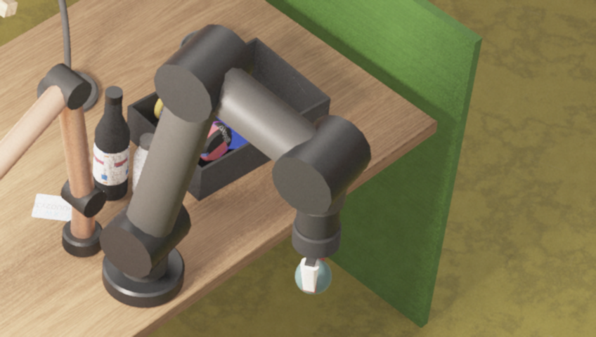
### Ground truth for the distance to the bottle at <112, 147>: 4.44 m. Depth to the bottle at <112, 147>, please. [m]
4.44 m

